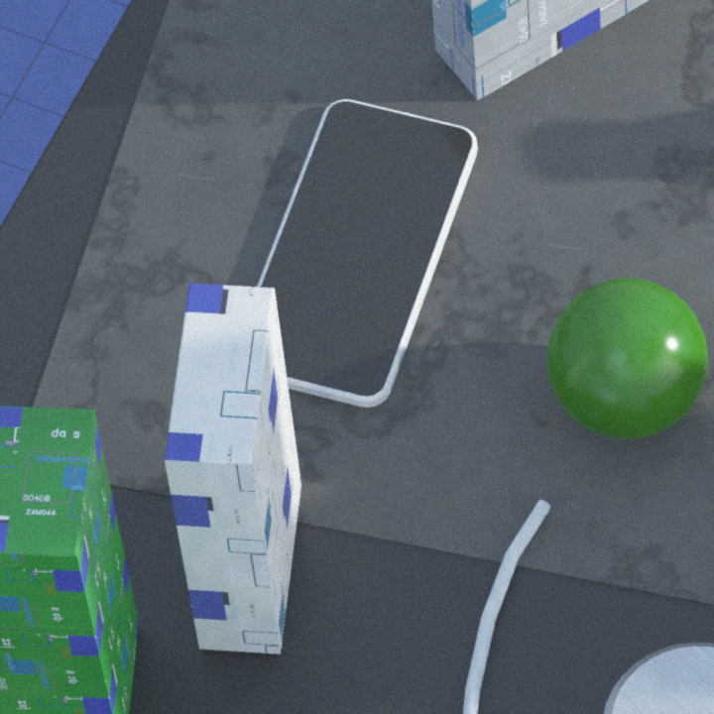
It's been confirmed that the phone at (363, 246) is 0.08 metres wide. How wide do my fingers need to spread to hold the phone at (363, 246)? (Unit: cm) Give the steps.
Physical size = 8.0 cm (your figure)
Answer: 8.0 cm
